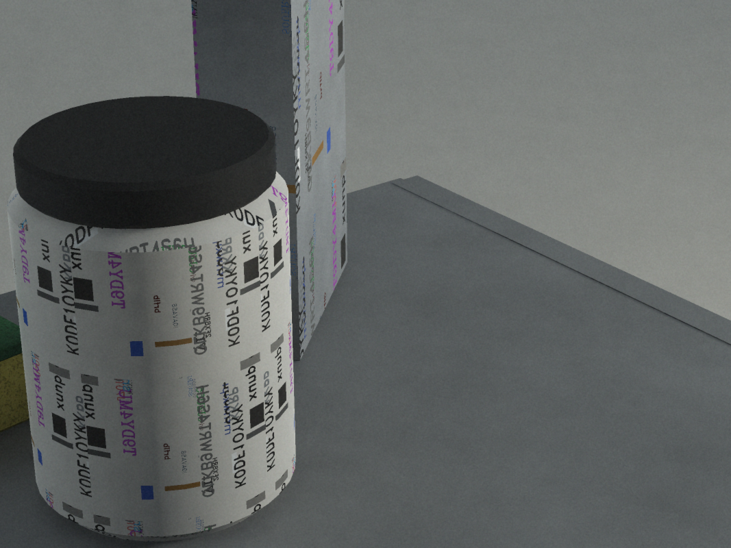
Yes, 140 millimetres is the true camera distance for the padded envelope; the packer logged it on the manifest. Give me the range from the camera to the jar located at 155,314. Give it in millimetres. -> 495 millimetres
